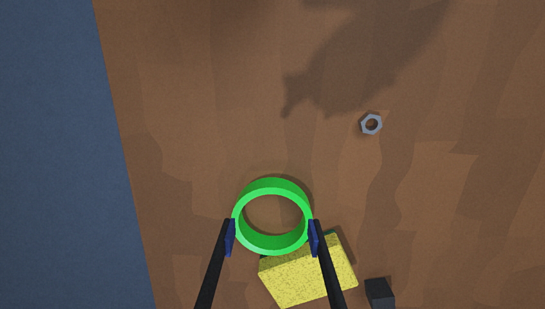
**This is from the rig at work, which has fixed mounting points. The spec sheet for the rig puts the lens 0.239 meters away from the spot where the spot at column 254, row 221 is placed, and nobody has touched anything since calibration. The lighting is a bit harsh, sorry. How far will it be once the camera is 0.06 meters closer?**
It works out to 0.179 meters.

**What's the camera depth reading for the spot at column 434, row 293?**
0.268 meters from the camera.

